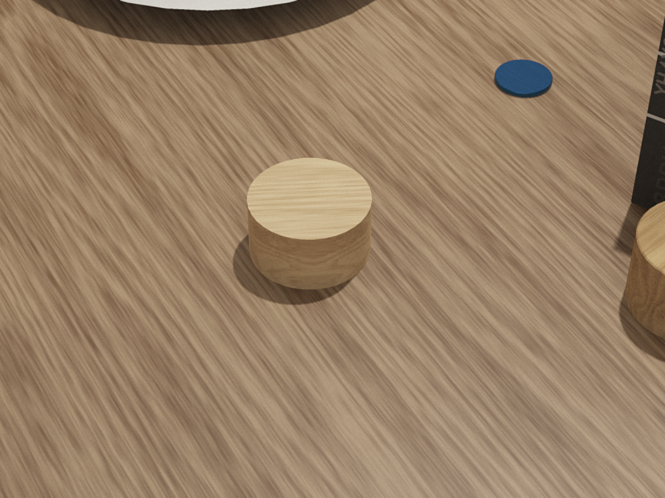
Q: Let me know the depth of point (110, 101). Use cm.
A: 53.5 cm
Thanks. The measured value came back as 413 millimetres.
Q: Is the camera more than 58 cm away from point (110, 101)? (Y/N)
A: N
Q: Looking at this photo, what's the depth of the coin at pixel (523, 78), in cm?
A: 41.9 cm
